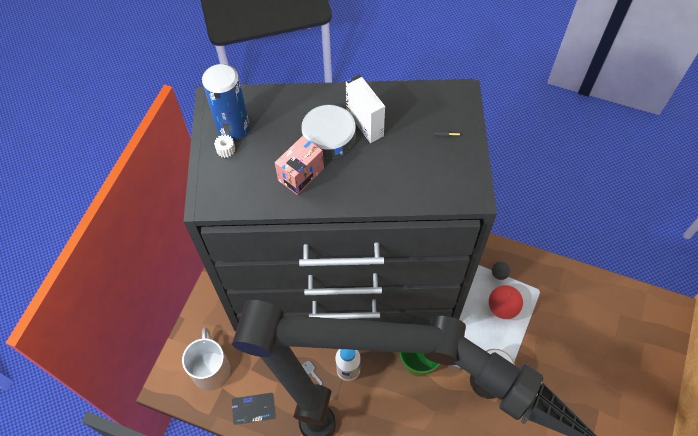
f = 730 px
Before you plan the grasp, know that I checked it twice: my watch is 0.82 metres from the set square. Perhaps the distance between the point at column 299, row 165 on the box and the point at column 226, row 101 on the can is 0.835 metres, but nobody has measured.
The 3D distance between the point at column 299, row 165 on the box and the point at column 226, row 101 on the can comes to 0.143 metres.
